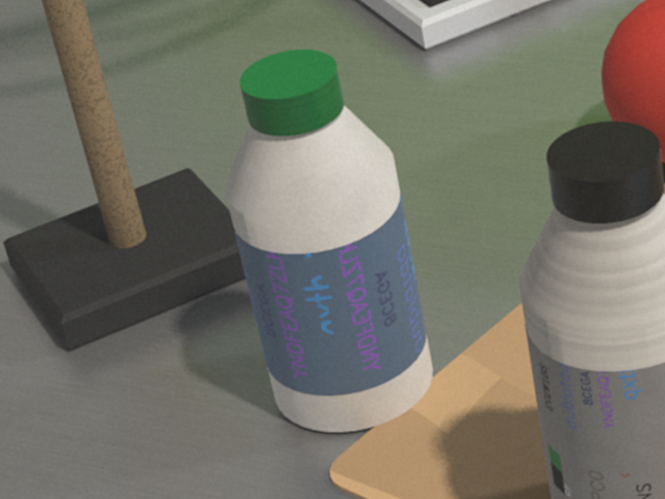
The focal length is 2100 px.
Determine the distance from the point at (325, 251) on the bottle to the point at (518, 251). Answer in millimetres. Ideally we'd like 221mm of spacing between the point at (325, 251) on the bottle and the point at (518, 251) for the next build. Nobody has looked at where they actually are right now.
130mm

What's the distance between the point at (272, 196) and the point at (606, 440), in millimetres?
134mm

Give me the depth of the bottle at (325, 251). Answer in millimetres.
641mm

